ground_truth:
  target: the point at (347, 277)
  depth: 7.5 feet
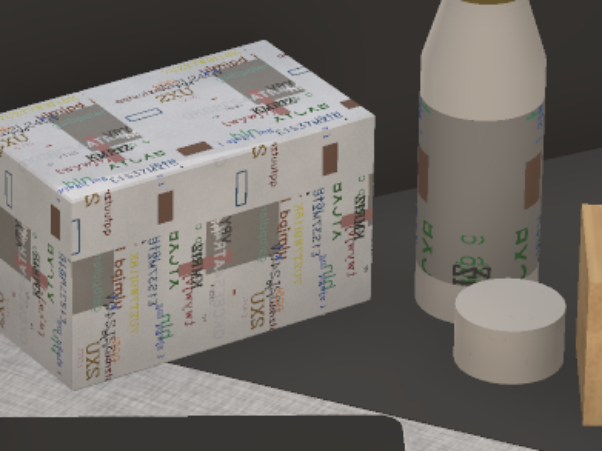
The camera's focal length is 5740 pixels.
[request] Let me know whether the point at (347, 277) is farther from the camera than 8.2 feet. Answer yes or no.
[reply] No
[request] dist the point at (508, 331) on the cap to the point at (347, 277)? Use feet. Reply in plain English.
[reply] It comes to 0.3 feet.
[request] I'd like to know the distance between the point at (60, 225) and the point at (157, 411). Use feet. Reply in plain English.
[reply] It comes to 0.3 feet.
